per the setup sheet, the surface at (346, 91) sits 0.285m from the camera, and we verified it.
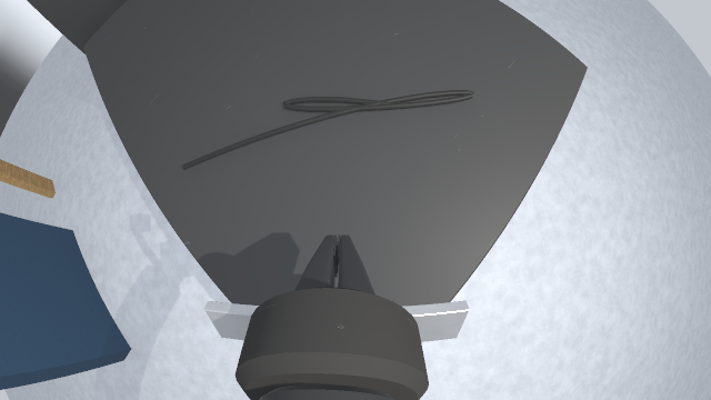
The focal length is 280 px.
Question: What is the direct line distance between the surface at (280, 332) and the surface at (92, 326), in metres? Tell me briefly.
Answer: I get 1.599m.

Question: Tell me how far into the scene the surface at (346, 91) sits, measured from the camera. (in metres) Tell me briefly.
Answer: Depth: 0.285m.

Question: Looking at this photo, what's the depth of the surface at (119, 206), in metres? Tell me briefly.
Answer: It's 1.157m away.

